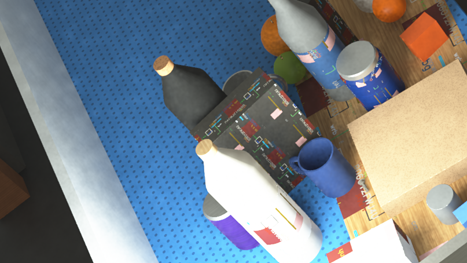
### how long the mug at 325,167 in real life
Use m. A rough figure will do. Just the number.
0.1

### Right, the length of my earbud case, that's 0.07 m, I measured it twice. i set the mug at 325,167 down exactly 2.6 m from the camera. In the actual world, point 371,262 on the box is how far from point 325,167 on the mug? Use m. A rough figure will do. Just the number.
0.2

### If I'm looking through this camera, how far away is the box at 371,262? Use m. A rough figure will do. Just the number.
2.5

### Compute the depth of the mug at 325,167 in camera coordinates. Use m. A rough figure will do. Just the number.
2.6

